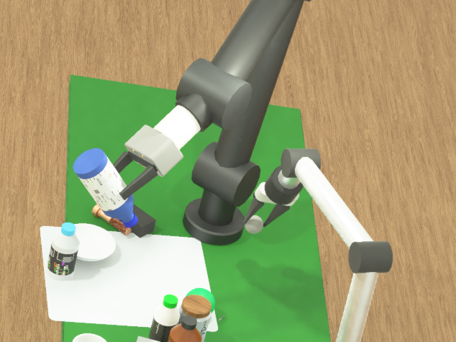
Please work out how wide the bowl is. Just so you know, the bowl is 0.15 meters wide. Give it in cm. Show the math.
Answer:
Real span: about 15.0 cm, as given
There's nothing to calculate: the width is 15.0 cm.
